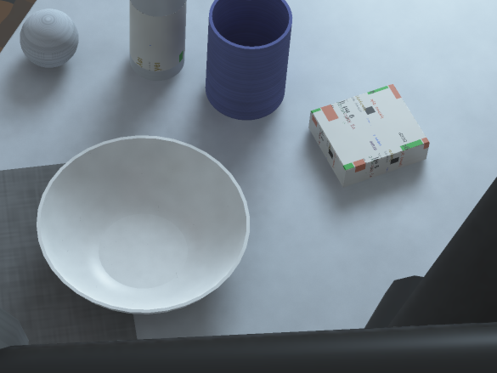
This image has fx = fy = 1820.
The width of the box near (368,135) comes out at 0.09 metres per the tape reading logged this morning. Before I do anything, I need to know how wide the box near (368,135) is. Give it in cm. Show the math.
Real size ≈ 9.0 cm (from the question)
So the width is 9.0 cm.
